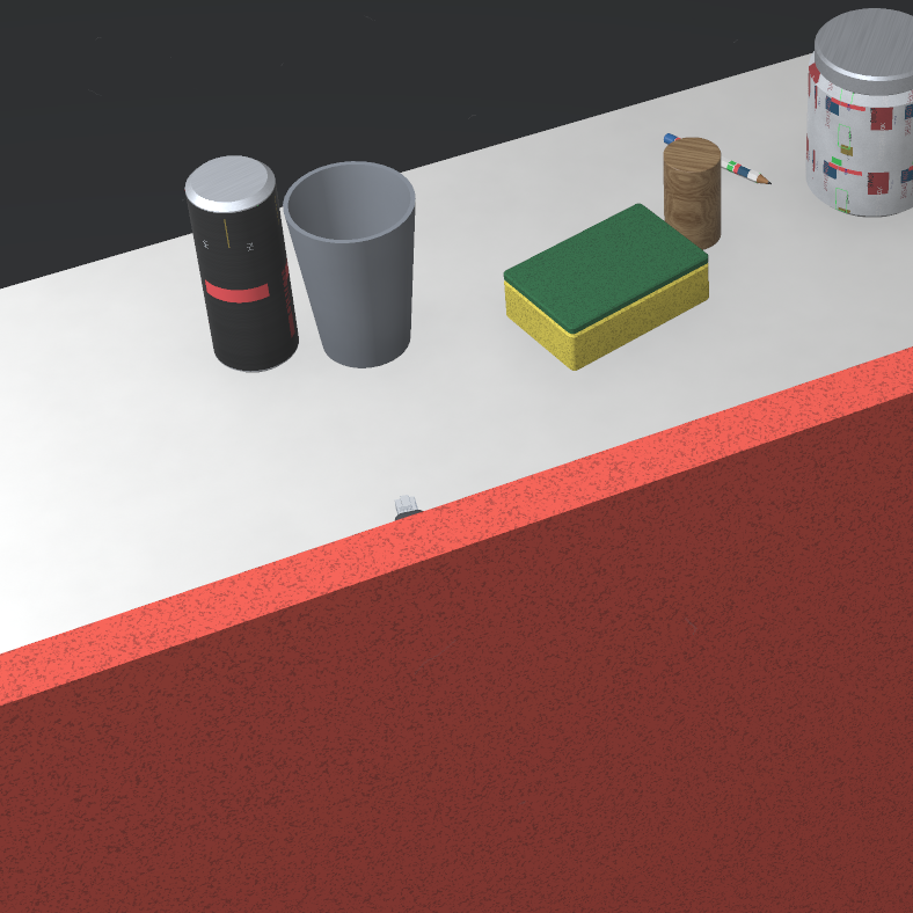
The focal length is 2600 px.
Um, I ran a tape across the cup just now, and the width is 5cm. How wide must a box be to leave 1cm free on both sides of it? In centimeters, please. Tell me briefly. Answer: It works out to 7cm.
